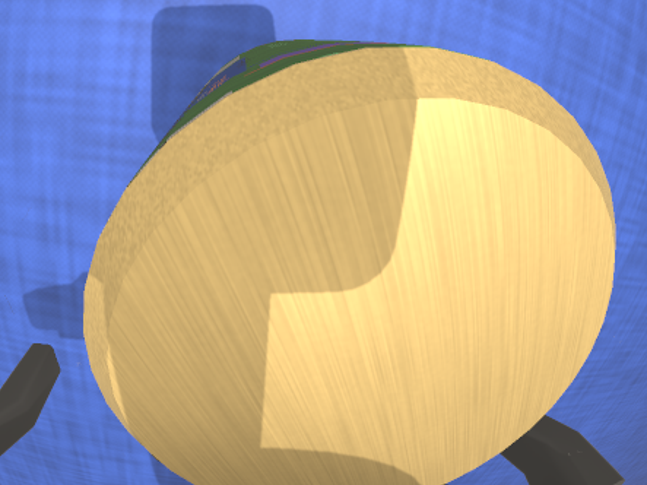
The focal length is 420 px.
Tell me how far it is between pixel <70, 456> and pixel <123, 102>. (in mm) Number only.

229

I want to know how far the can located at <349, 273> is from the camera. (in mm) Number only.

38

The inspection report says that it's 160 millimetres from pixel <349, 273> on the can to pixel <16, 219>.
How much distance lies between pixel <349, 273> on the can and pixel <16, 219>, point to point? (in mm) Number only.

160

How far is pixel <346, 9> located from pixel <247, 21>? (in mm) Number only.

34

